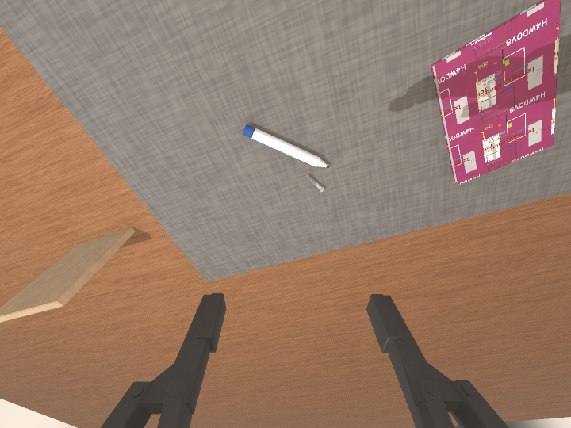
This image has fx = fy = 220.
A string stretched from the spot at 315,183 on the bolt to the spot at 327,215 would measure 7.8cm.
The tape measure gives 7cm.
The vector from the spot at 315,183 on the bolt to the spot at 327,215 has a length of 7cm.
